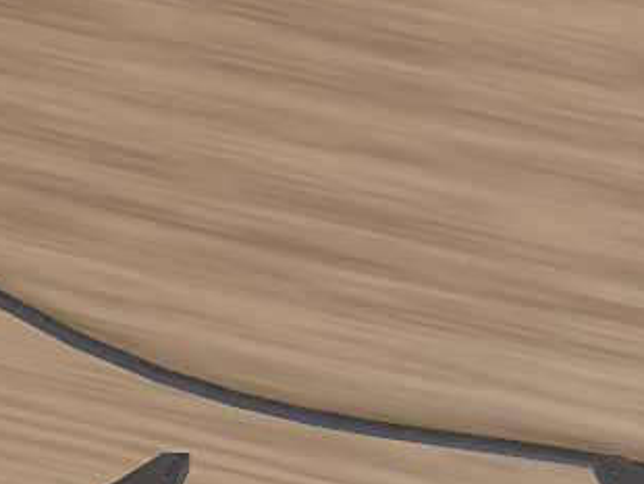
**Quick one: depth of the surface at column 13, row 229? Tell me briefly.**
26.4 cm, roughly.

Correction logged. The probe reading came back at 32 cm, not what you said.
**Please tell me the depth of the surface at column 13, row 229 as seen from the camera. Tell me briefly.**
I'll go with the given 32 cm.

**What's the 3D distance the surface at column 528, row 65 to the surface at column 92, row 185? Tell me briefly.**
It comes to 18.4 cm.

